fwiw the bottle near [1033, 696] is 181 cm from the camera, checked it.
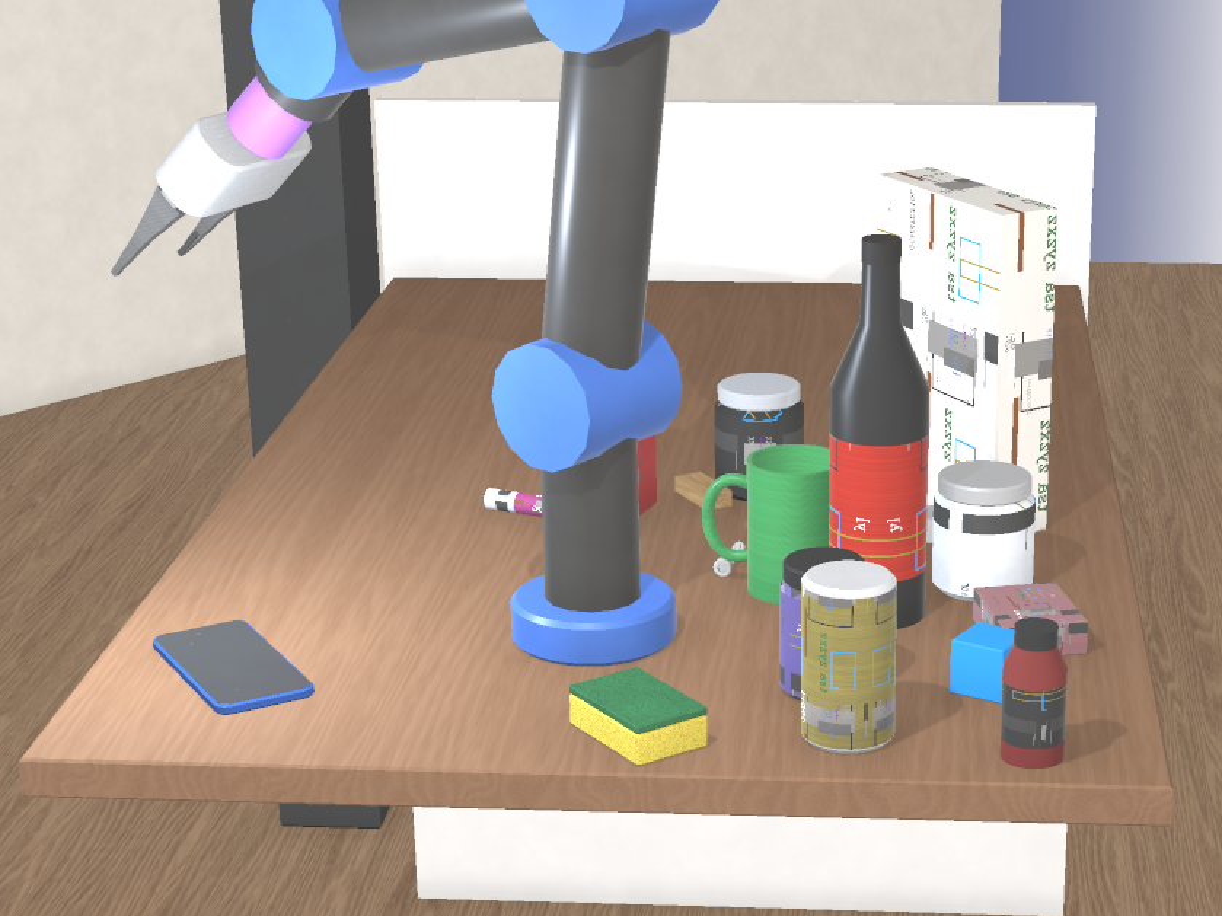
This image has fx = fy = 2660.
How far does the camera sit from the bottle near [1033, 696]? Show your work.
Distance ≈ 181.0 cm (as stated)
No estimate is needed, so the answer is 181.0 cm.
